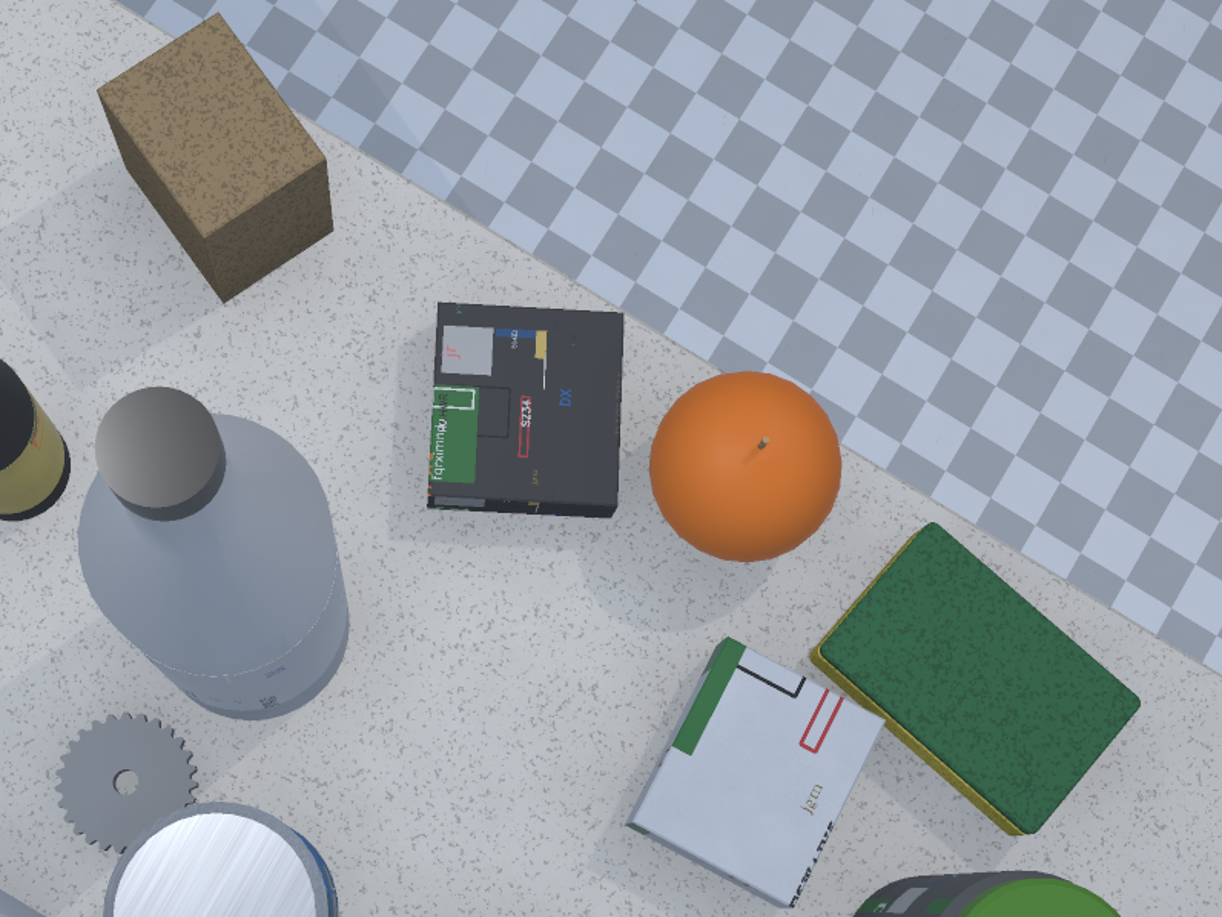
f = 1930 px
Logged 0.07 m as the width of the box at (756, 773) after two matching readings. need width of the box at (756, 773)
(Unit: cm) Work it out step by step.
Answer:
Actual size ≈ 7.0 cm (your figure)
Answer: 7.0 cm
